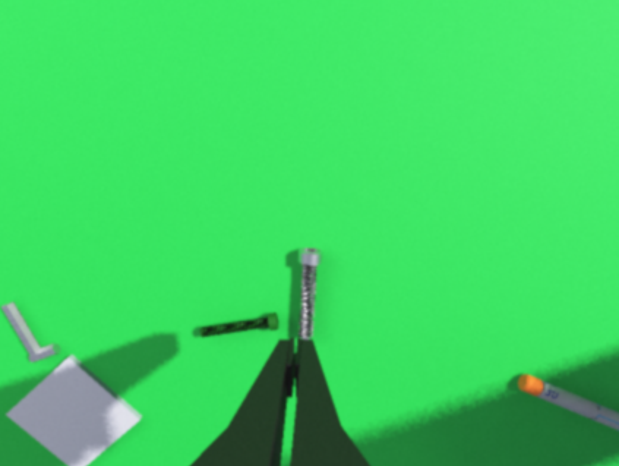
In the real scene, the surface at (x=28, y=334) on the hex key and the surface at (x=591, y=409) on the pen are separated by 30.9 centimetres, point to point.
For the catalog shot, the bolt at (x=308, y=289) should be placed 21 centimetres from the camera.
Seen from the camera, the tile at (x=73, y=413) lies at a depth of 25.3 centimetres.
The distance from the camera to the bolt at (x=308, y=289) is 22.8 centimetres.
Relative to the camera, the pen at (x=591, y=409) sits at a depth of 24.1 centimetres.
